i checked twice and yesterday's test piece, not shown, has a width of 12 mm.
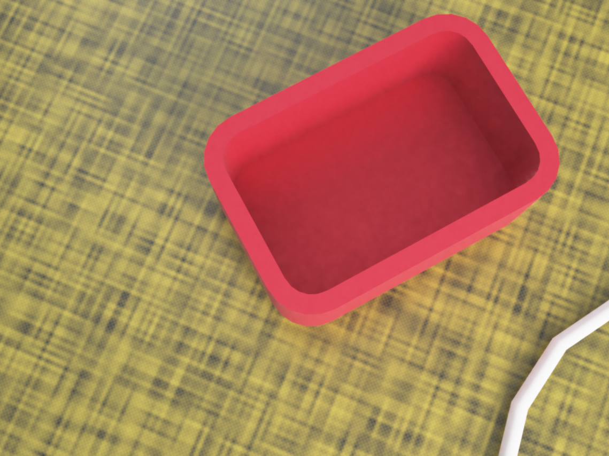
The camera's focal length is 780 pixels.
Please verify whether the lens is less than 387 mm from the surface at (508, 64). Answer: yes
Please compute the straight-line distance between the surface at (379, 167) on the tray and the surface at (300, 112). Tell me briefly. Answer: About 38 mm apart.
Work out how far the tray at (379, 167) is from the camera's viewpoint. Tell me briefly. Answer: Approximately 269 mm.
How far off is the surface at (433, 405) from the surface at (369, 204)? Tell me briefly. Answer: Roughly 70 mm.
